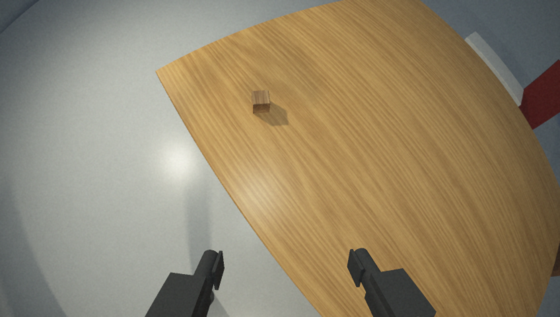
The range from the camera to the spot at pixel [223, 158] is 42.8 cm.
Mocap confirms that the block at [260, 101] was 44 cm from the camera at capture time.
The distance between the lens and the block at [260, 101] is 44 cm.
